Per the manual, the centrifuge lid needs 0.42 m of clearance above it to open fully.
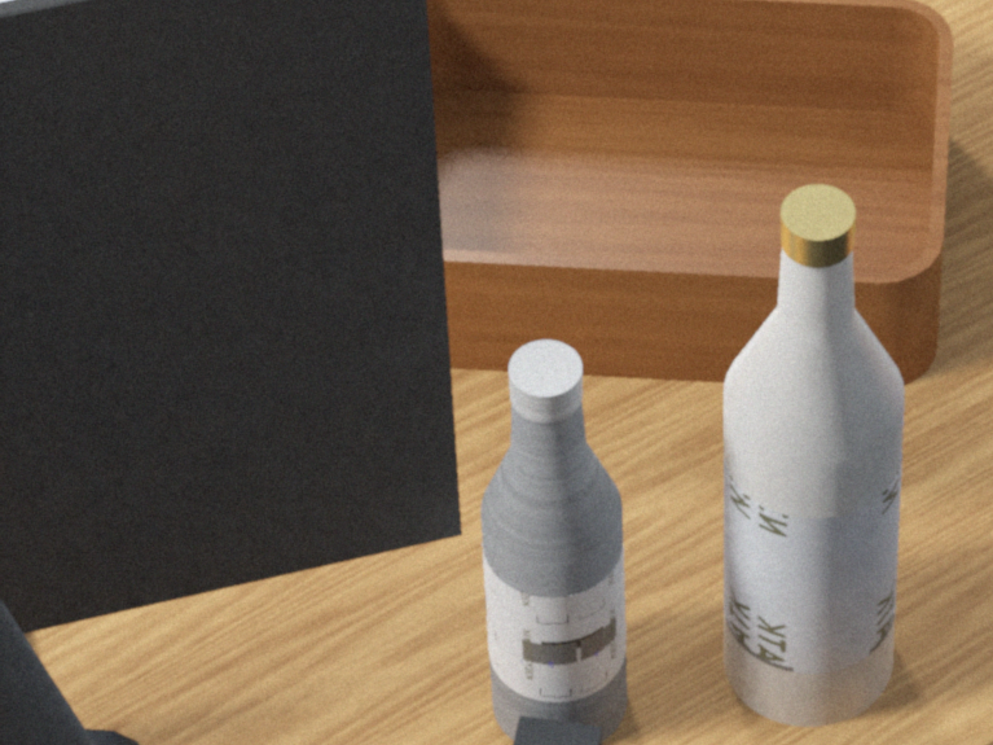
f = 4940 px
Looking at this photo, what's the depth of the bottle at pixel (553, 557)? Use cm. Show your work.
Actual span ≈ 5.9 cm
Opposite edges: (483, 544), (623, 539)
Span in pixels = √((623 − 483)² + (544 − 539)²) = 140 px
Distance = focal length × actual span ÷ span in pixels = 4940 × 5.9 ÷ 140 = 208.2 cm
